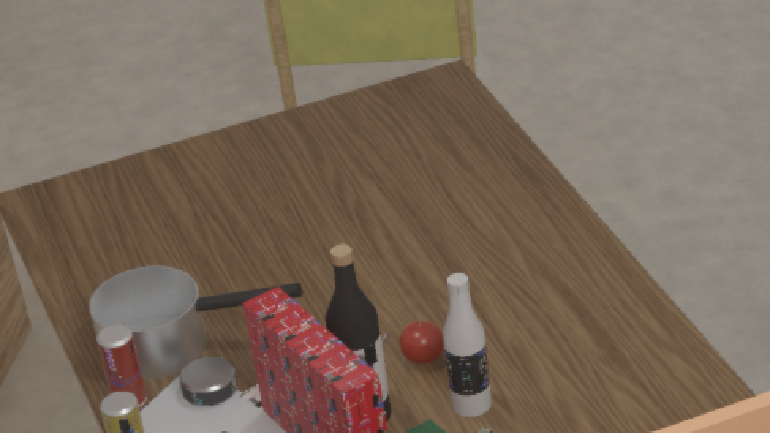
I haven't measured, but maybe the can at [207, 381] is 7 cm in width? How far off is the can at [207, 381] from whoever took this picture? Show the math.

True size ≈ 8.4 cm
Edges: (181, 381), (236, 381)
Size in pixels = 236 − 181 = 55 px
Focal length ≈ 2150 px
Depth = focal length × true size ÷ size in pixels = 2150 × 8.4 ÷ 55 = 328.4 cm
